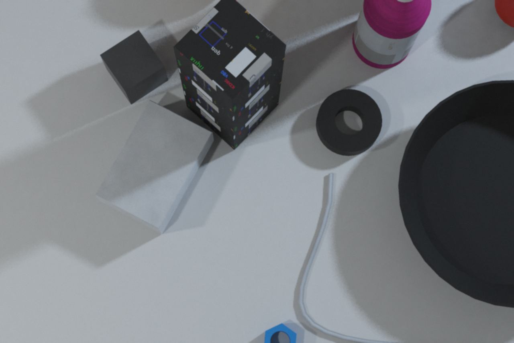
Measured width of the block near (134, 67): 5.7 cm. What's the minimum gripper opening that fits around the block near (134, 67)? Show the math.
True span ≈ 5.7 cm, as given
So the width is 5.7 cm.
